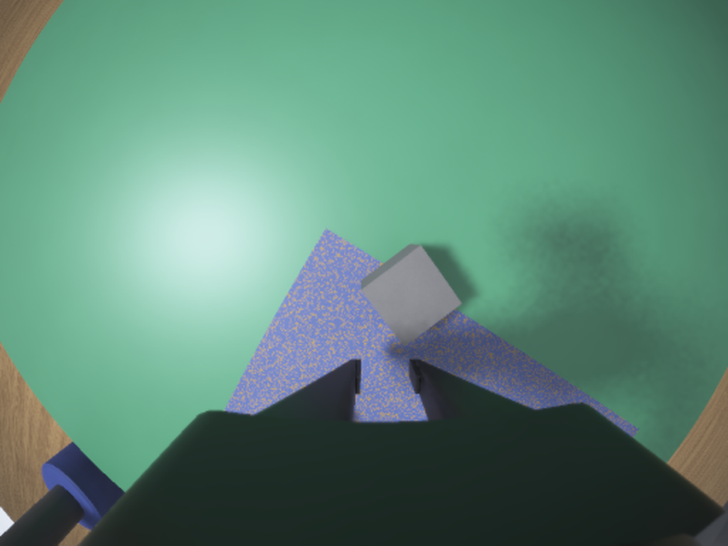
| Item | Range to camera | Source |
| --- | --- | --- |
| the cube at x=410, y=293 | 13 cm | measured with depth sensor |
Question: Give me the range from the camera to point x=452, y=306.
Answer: Depth: 13.1 cm.

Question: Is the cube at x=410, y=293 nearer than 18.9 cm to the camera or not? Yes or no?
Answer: yes

